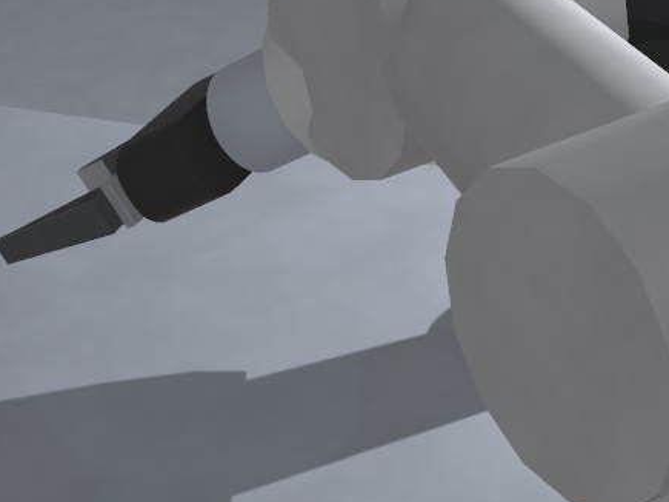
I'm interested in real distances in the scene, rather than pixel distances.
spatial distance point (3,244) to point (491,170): 47.9 cm
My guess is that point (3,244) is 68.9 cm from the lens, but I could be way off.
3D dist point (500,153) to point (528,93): 2.2 cm
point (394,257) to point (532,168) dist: 70.1 cm
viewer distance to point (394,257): 127 cm
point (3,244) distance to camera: 102 cm
